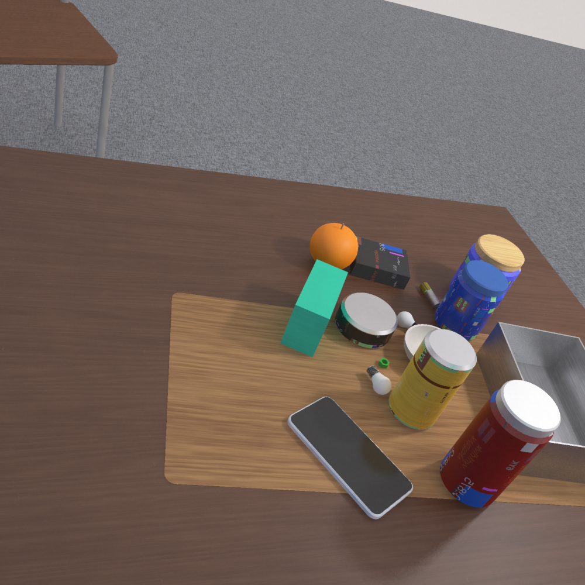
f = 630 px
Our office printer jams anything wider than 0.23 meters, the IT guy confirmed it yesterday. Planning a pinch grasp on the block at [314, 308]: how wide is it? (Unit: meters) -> 0.047
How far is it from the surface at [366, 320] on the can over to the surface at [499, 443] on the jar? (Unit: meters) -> 0.27
